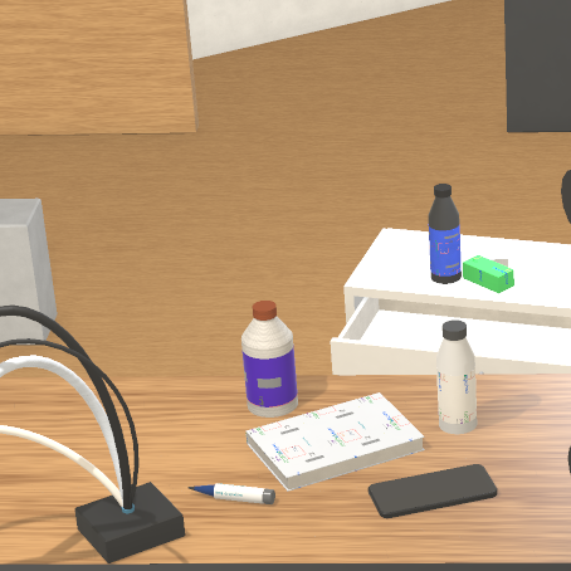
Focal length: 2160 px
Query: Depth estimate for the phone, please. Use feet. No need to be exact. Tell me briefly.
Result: 8ft or so.
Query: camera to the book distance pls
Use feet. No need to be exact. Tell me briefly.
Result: 9ft from the camera.
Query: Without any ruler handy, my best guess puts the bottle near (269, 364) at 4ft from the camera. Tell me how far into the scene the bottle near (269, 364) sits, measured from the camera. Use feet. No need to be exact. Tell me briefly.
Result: About 9ft.
